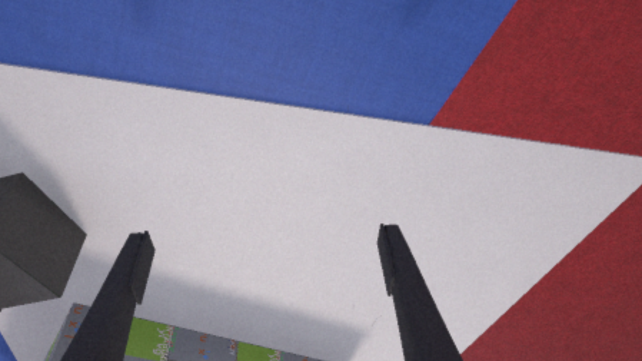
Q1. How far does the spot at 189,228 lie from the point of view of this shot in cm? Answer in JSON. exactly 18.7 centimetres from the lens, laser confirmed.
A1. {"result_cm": 18.7}

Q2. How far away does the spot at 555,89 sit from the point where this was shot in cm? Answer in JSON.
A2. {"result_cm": 98.4}

